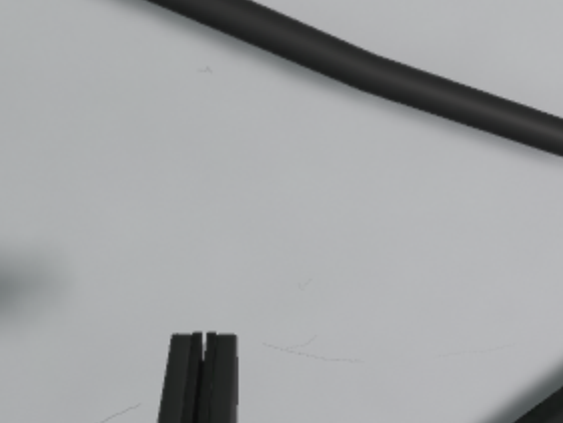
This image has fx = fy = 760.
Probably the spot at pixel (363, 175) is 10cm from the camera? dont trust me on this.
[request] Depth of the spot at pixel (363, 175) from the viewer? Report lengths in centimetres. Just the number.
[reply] 13.3
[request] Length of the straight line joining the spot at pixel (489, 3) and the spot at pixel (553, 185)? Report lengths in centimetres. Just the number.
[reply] 3.8
